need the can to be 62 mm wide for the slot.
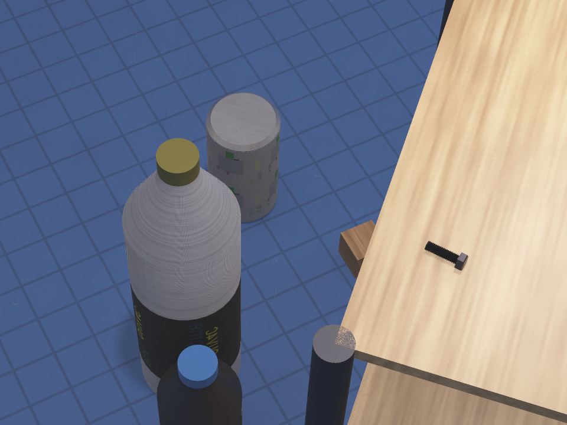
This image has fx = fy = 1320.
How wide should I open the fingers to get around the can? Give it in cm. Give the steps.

Distance from the camera: about 118.9 cm
Edges: (207, 157), (278, 157)
Apparent size = 278 - 207 = 71 px
Actual size = distance from the camera * apparent size / focal length = 118.9 * 71 / 1320 = 6.4 cm
